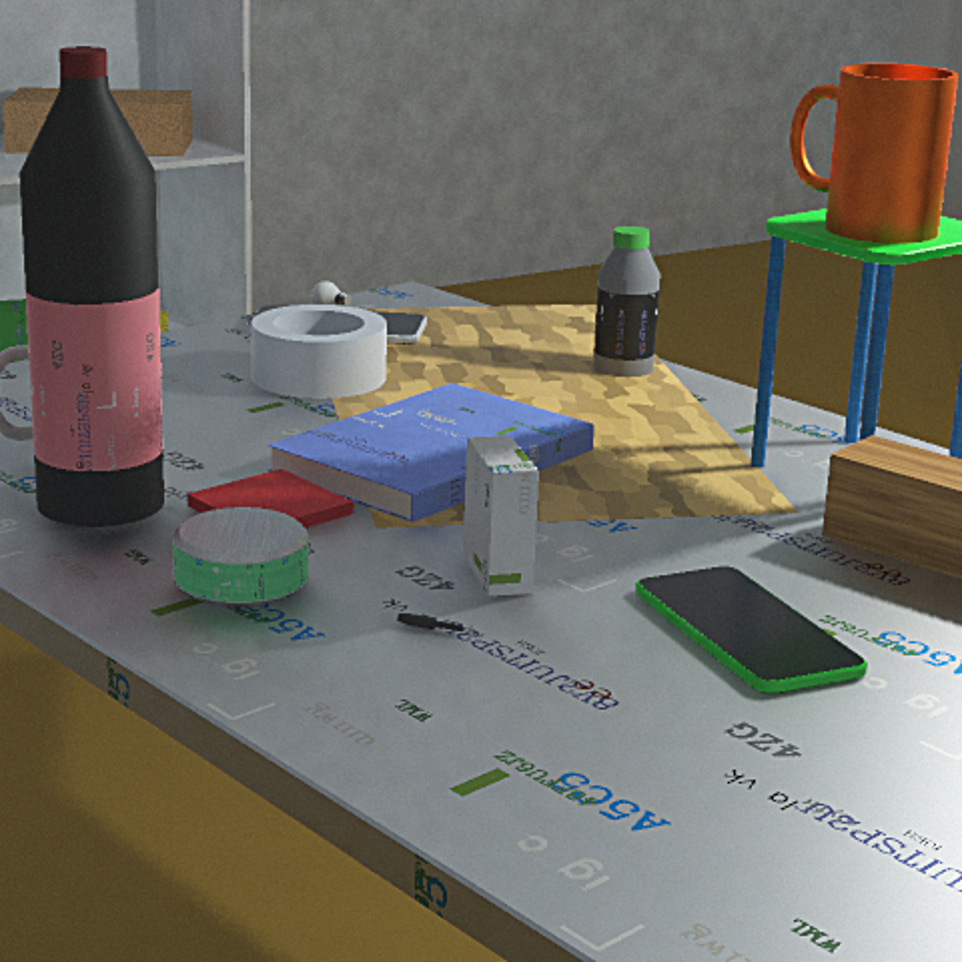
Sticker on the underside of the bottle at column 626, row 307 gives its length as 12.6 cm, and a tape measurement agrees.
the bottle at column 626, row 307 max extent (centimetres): 12.6
